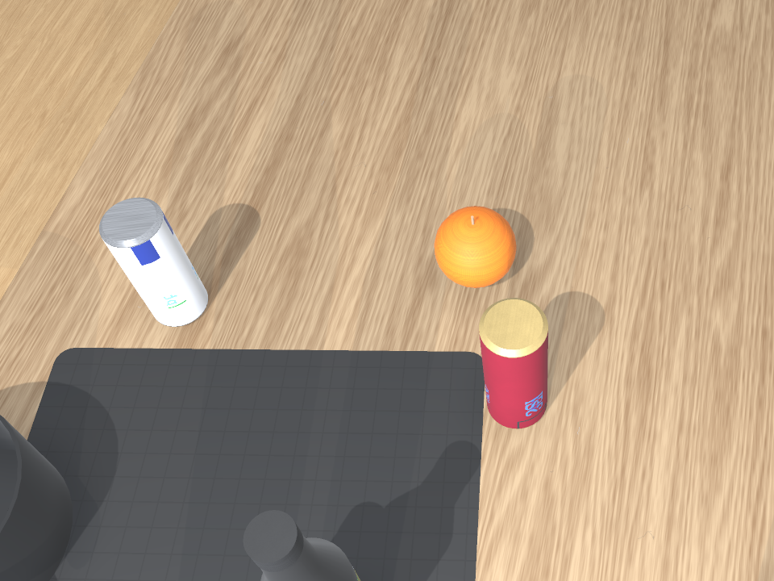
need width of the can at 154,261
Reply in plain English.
Roughly 5.2 cm.
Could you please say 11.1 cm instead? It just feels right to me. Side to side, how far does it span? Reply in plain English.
Maybe 5.2 cm.
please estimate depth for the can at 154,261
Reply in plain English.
Approximately 77.3 cm.
